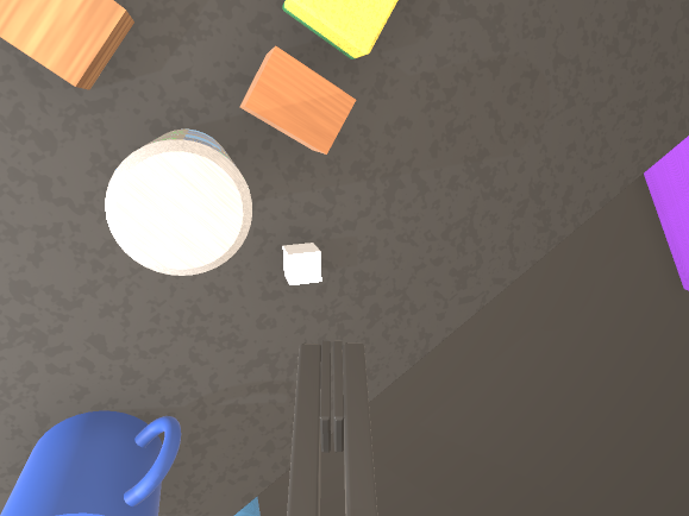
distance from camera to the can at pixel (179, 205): 164 mm
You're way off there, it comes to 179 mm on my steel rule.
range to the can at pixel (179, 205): 179 mm
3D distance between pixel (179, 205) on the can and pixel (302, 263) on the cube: 160 mm
